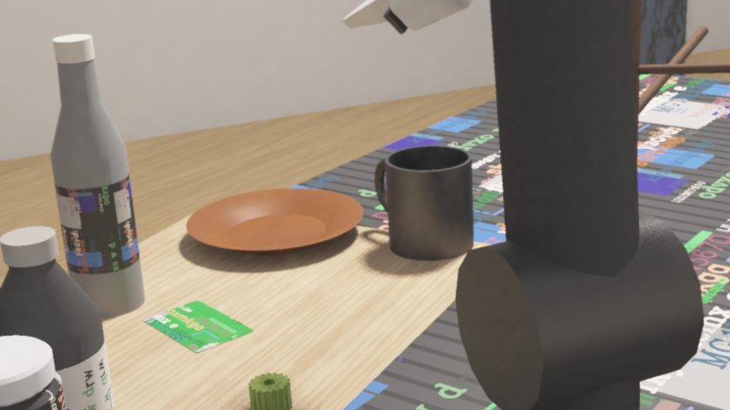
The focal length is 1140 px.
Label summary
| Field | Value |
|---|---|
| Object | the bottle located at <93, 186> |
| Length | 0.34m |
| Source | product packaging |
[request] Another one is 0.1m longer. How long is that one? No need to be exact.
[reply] 0.44m
